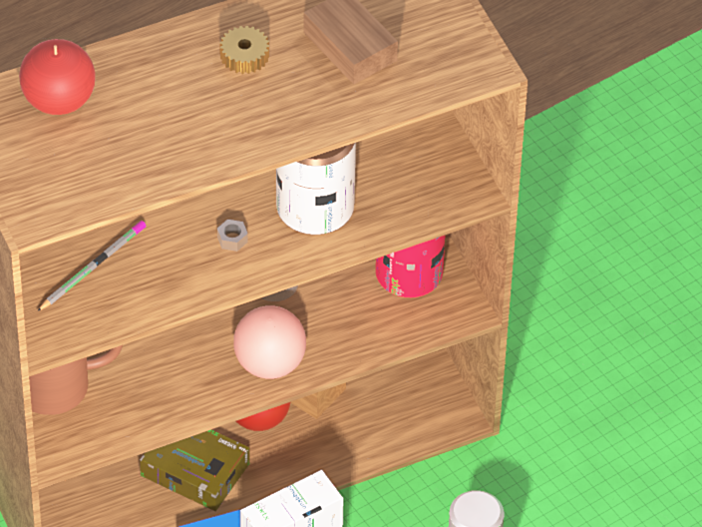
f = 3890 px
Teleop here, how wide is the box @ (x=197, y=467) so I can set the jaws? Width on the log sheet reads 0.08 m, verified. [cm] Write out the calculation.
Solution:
Physical size ≈ 8.0 cm (given)
No estimate is needed, so the answer is 8.0 cm.
